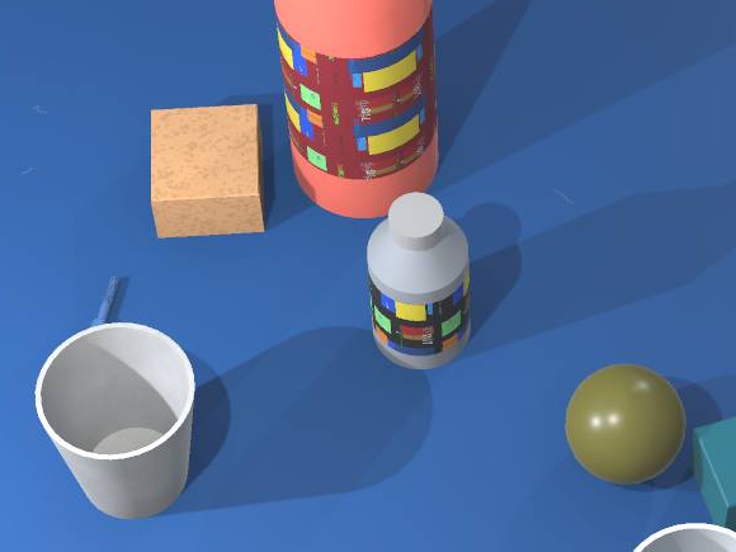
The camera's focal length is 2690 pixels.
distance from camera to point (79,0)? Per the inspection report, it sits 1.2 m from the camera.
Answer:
That's 1.2 m.
